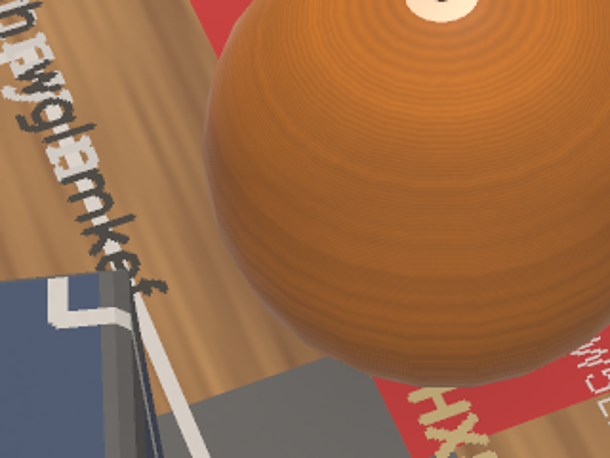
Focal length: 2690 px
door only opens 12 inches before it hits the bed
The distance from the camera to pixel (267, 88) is 13 inches.
